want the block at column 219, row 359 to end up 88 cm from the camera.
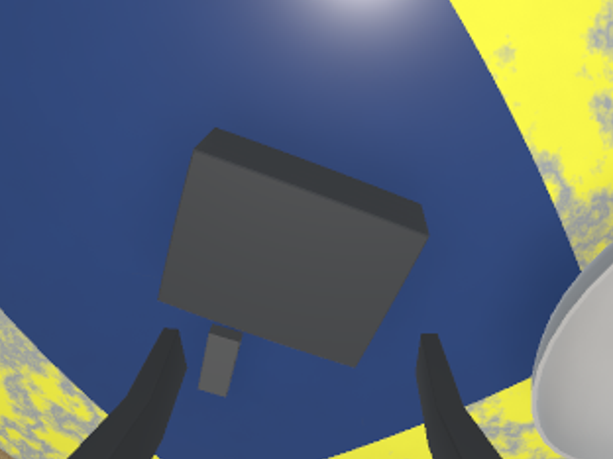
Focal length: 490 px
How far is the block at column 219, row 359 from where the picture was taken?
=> 29.7 cm
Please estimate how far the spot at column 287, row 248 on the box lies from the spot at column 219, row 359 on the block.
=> 11.3 cm
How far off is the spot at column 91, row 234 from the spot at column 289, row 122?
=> 13.9 cm
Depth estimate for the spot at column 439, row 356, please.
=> 12.3 cm
